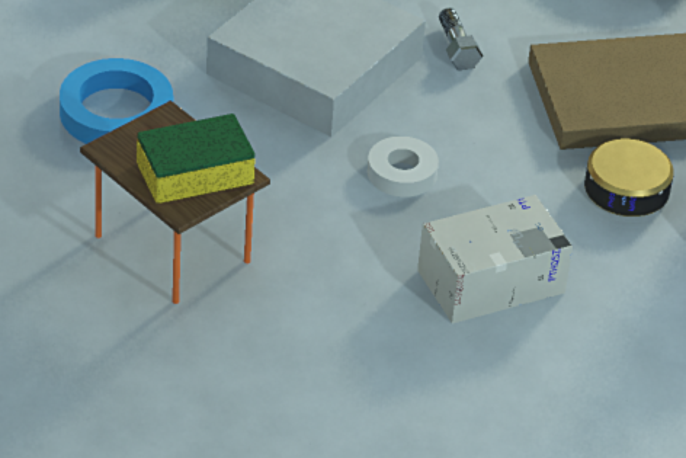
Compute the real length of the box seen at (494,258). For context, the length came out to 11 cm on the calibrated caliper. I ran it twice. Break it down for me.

Physical size = 11.0 cm (your figure)
So the length is 11.0 cm.
